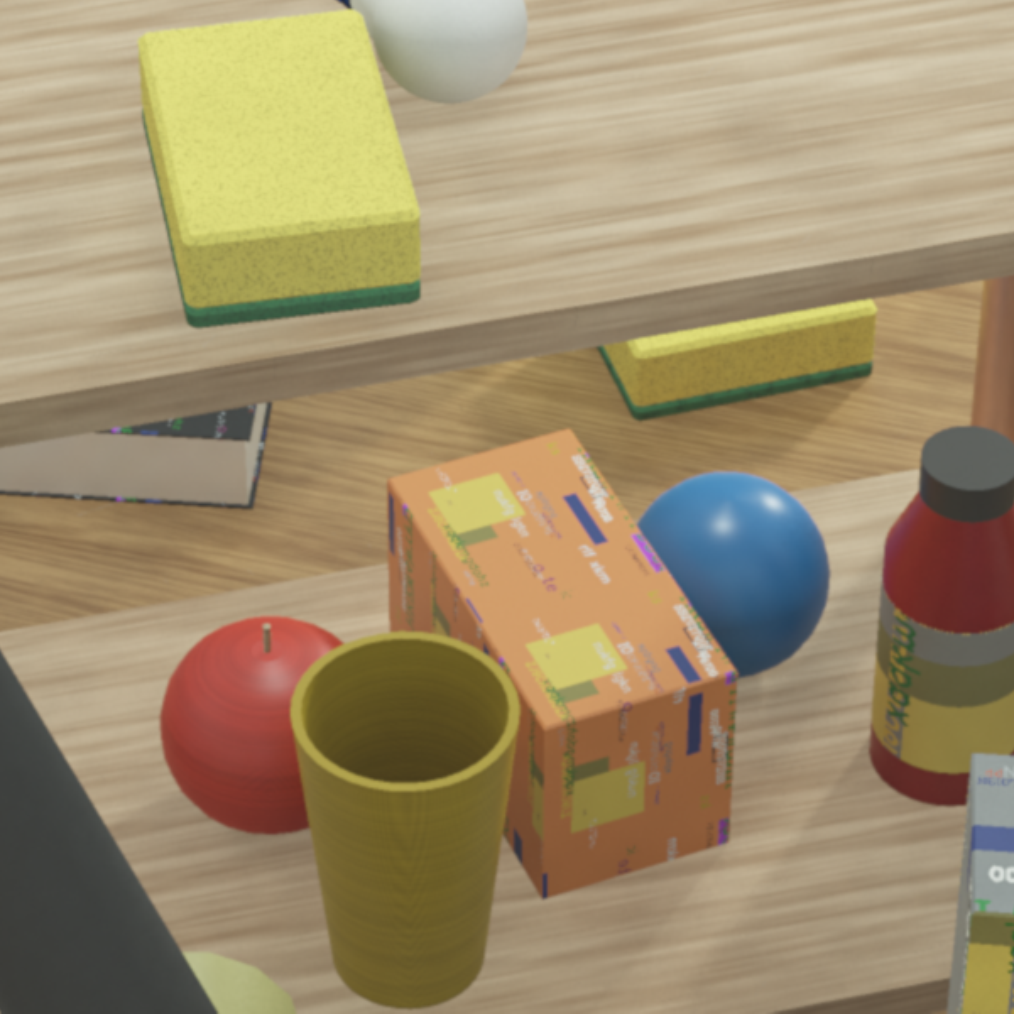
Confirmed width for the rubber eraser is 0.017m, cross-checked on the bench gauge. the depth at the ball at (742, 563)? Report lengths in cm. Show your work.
Physical size ≈ 4.9 cm
Endpoints: (688, 600), (812, 518)
Apparent size = √((812 − 688)² + (600 − 518)²) = 149 px
Focal length ≈ 4480 px
Distance = focal length × physical size / apparent size = 4480 × 4.9 / 149 = 147.3 cm
